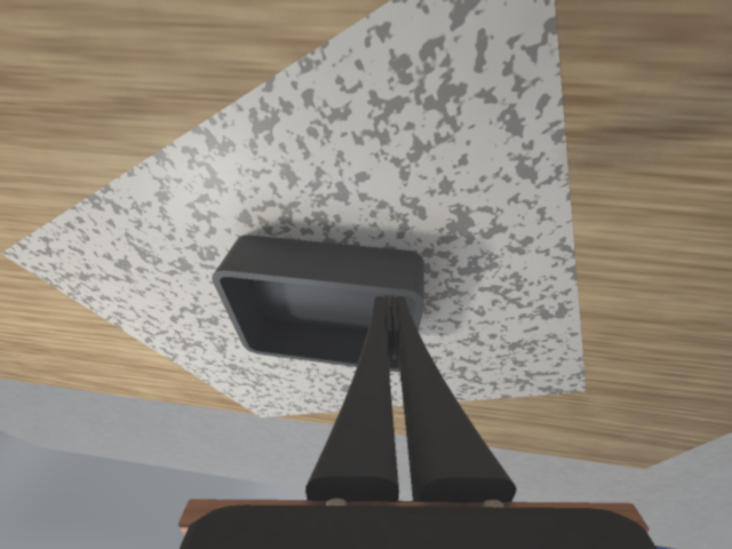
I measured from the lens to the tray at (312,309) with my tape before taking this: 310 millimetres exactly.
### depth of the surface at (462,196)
The depth is 208 millimetres.

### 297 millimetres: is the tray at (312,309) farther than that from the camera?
Yes.

